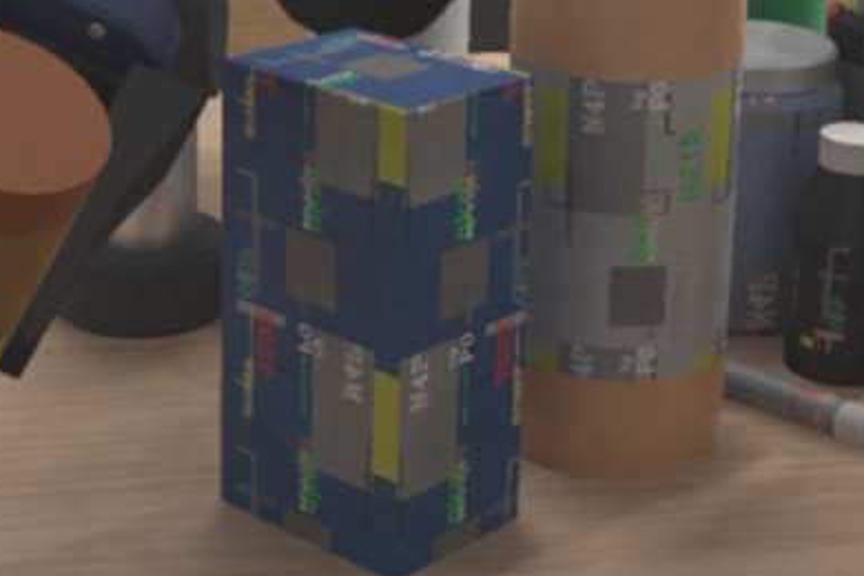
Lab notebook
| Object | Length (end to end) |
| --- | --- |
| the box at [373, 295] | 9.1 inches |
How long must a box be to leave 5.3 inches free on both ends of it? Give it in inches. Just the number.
19.7
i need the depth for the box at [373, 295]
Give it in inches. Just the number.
34.3
